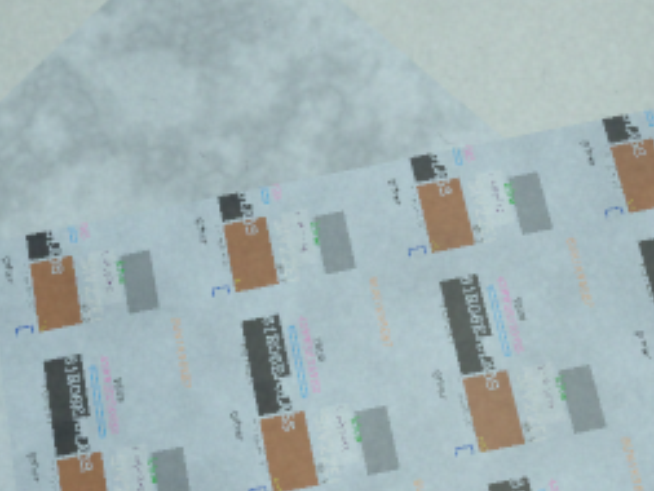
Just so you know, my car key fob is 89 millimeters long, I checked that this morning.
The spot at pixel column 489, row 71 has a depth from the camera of 464 millimeters.
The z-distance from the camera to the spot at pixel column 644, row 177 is 450 millimeters.
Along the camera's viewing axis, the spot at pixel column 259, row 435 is 426 millimeters out.
